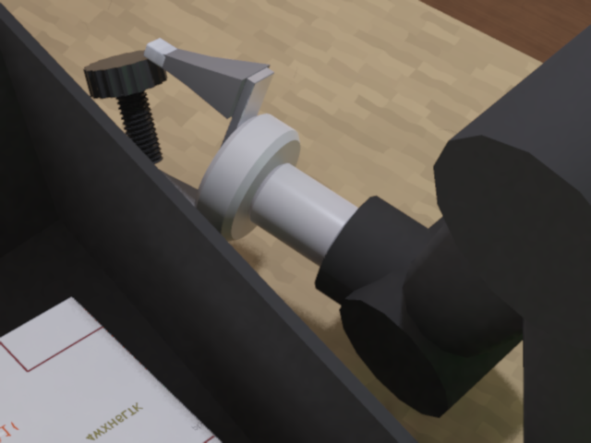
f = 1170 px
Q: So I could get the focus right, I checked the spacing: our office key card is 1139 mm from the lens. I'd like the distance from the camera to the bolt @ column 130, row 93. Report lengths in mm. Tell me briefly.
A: The bolt @ column 130, row 93 sits about 688 mm away.
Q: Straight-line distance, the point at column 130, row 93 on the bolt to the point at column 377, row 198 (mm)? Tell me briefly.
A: ~158 mm
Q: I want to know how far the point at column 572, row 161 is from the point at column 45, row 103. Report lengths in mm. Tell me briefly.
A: About 384 mm, straight-line.
